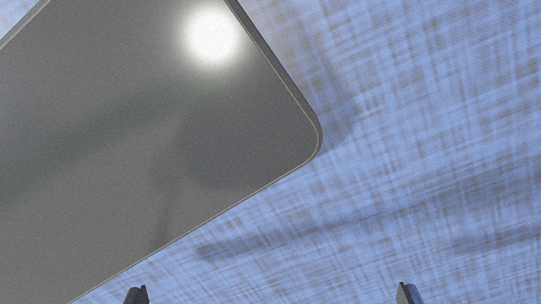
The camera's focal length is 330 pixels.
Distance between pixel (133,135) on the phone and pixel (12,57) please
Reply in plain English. Just about 34 mm.
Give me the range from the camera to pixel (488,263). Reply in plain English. It's about 137 mm away.
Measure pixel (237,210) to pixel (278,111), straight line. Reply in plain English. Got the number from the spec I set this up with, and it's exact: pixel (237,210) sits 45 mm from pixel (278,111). From what you told me, 45 mm.
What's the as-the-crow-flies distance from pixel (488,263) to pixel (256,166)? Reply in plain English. 108 mm
